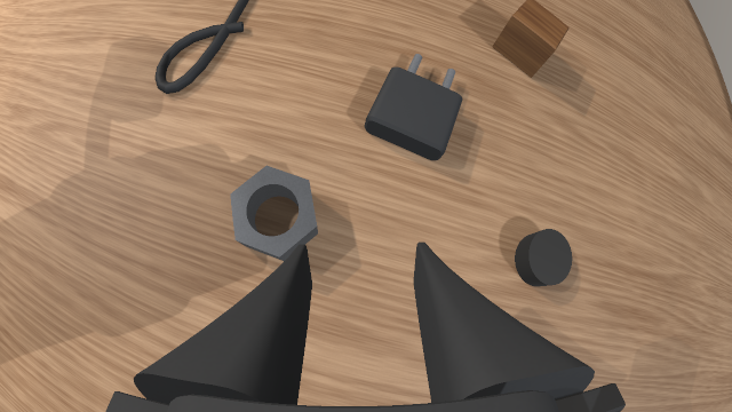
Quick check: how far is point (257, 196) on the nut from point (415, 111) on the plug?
7.8 cm

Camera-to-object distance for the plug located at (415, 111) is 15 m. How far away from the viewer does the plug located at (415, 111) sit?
That 15 m doesn't fit this picture. I'd estimate 14.7 cm.

